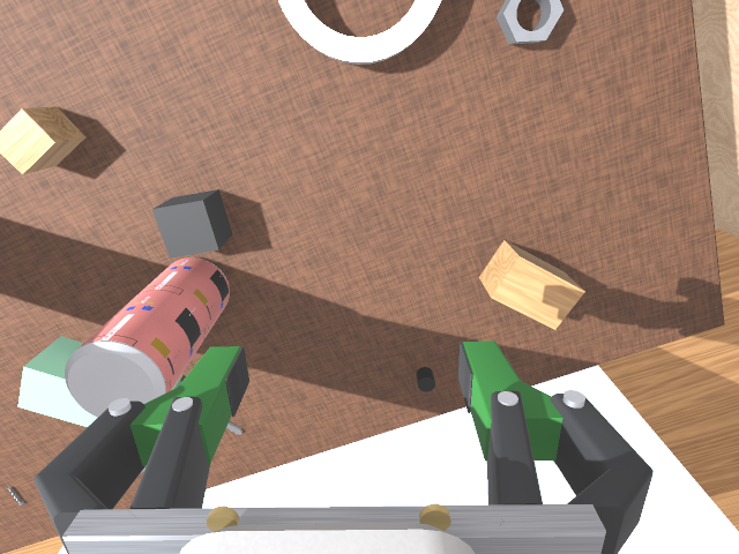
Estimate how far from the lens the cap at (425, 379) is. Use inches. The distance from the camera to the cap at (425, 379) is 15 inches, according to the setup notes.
15 inches
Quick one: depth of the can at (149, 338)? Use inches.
9.7 inches
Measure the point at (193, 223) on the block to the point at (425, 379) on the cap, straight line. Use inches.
8.7 inches
